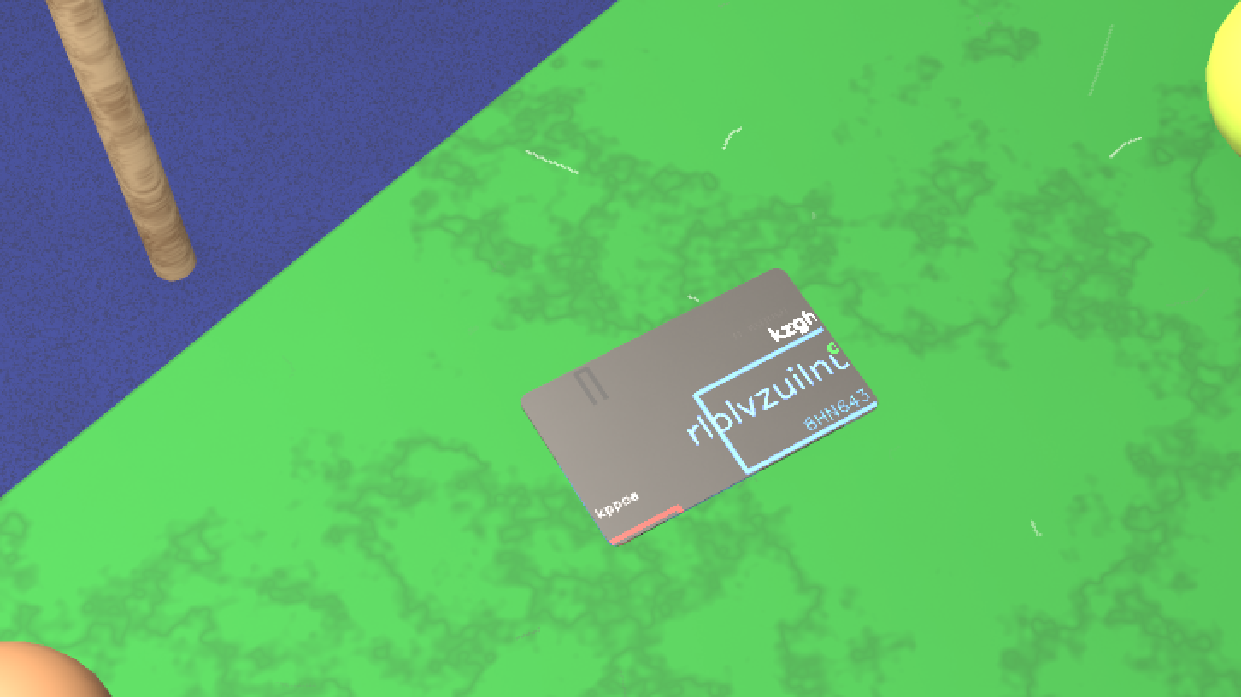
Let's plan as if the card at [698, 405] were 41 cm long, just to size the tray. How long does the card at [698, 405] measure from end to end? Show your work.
Depth ~ 63.5 cm
Opposite edges: (565, 473), (829, 333)
Size in the image = sqrt((829 - 565)**2 + (473 - 333)**2) = 299 px
Focal length ~ 2290 px
True size = depth * size in the image / focal length = 63.5 * 299 / 2290 = 8.3 cm
